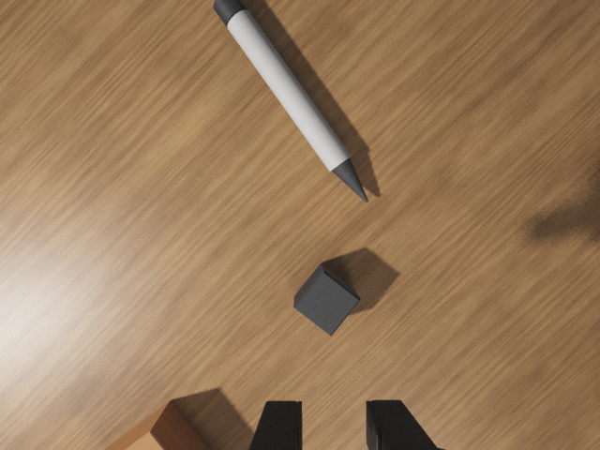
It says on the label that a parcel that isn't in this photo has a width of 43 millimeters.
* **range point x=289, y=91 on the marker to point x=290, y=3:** 58 millimeters
